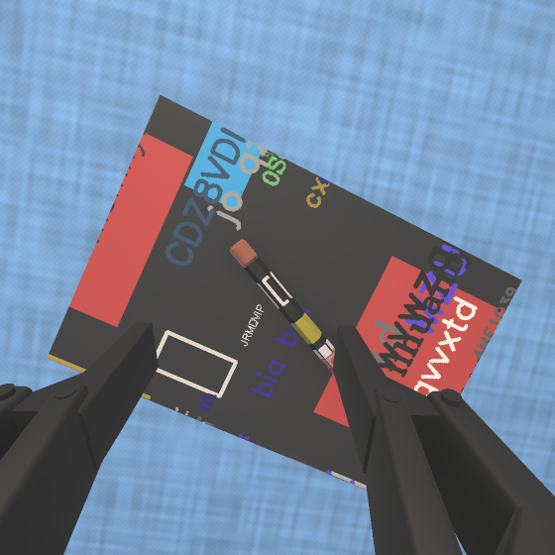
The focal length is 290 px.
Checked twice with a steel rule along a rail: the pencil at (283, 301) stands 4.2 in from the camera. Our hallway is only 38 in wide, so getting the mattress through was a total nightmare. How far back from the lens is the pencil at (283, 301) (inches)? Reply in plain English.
Using the given value, 4.2 in.
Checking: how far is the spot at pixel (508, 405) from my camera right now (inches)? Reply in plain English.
5.2 in from the camera.
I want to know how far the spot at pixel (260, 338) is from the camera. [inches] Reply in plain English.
4.5 in.
